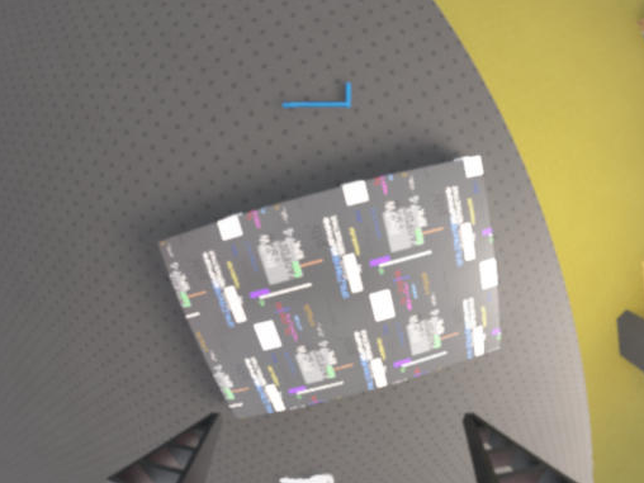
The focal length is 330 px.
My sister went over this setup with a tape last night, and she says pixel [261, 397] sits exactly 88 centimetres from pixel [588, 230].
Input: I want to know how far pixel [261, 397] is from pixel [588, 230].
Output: 88 centimetres
